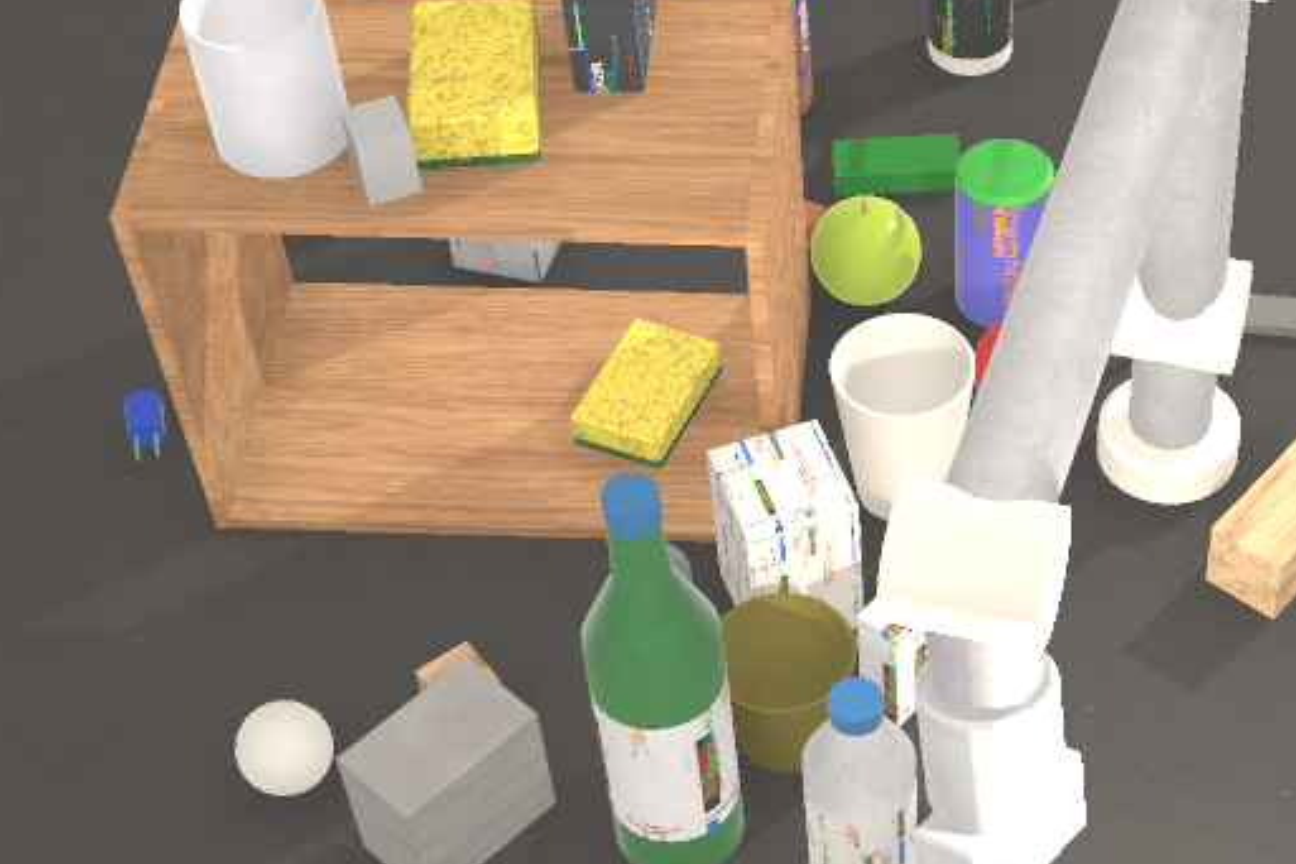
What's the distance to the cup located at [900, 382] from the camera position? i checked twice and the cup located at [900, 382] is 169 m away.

That 169 m doesn't fit this picture. I'd estimate 169 centimetres.

